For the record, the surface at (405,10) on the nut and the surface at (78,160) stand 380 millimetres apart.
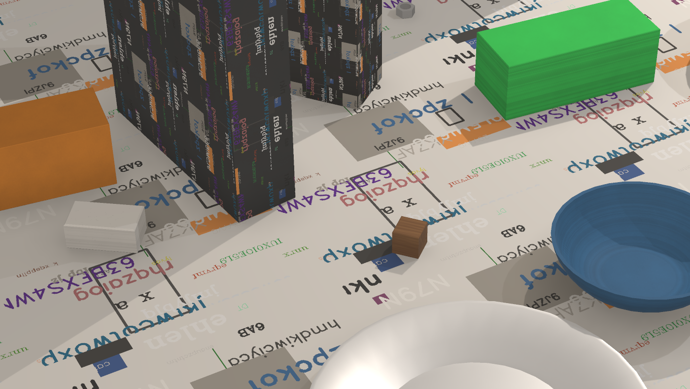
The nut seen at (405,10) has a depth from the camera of 1488 millimetres.
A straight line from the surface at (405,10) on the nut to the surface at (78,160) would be 380 millimetres long.
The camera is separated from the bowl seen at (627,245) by 1217 millimetres.
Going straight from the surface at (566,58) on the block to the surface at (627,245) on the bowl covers 202 millimetres.
